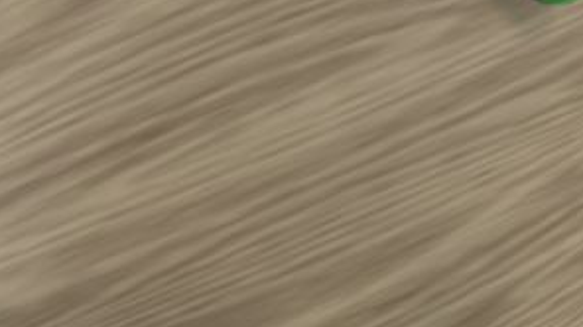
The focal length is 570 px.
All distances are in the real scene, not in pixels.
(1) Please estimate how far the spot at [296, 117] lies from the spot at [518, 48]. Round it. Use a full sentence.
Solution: The distance from the spot at [296, 117] to the spot at [518, 48] is 6 cm.
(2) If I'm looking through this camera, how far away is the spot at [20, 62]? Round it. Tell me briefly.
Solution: The spot at [20, 62] sits 9 cm from the camera.
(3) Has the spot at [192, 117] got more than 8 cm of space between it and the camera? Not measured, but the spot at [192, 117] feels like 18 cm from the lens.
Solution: Yes
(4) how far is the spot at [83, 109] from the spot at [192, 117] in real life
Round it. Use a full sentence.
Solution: The straight-line distance between the spot at [192, 117] and the spot at [83, 109] is 2 cm.
